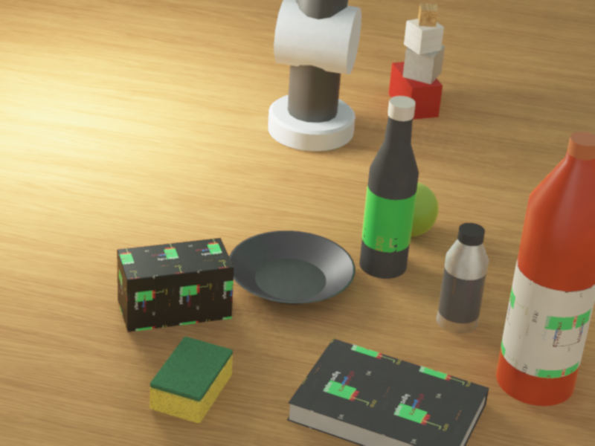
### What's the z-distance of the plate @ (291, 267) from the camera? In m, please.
1.61 m

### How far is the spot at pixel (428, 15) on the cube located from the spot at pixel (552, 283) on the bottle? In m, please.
0.69 m

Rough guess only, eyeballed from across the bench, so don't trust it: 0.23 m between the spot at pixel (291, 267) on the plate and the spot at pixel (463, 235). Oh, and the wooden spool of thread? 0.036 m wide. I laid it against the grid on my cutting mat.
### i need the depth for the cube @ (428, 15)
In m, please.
1.91 m

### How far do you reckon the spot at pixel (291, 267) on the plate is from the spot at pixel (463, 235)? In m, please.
0.25 m

